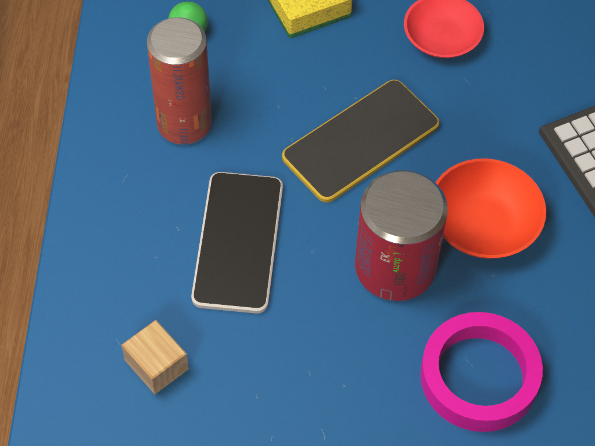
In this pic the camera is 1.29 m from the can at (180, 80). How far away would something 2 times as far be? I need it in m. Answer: 2.58
